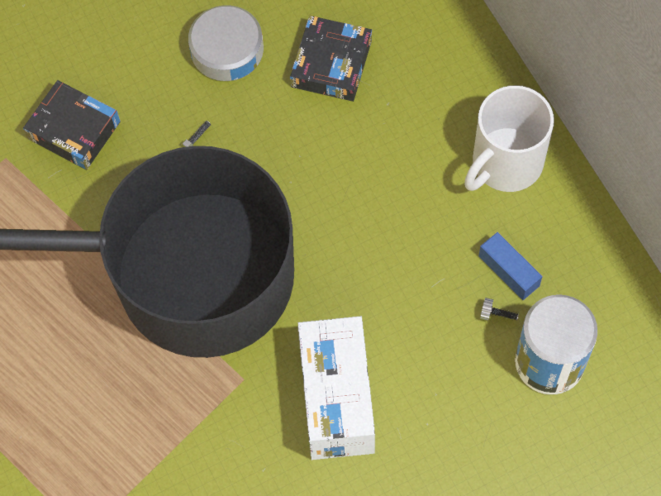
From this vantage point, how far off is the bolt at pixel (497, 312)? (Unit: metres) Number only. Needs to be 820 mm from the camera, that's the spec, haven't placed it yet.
1.72
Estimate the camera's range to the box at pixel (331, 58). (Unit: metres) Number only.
1.83
